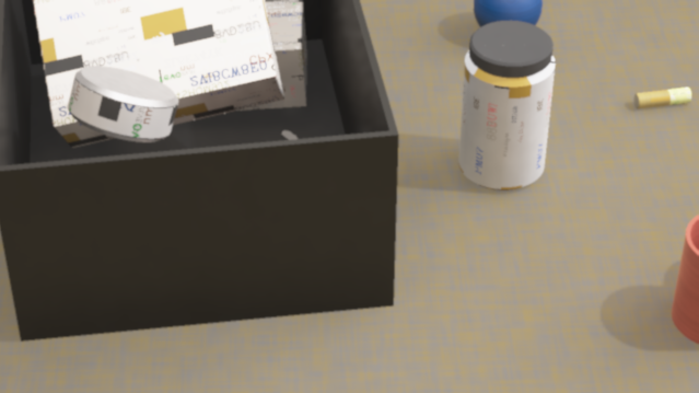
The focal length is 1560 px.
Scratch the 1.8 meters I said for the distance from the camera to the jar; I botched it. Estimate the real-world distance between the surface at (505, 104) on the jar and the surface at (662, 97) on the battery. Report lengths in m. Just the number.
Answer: 0.22
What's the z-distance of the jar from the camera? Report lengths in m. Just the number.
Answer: 1.3
